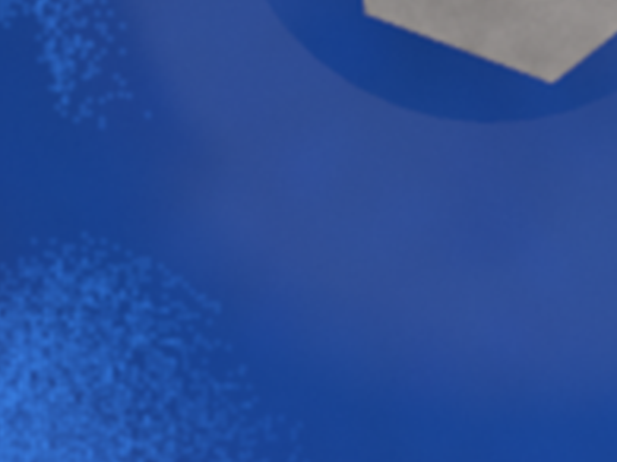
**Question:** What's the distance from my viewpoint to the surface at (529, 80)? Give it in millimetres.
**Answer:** Around 162mm

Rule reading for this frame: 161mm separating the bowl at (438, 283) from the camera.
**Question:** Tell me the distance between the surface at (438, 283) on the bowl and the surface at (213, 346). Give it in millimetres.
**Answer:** Around 30mm

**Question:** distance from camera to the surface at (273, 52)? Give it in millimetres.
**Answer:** Around 161mm

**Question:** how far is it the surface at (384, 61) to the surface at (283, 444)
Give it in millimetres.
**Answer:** Around 50mm

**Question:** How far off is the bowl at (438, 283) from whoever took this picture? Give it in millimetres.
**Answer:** 161mm

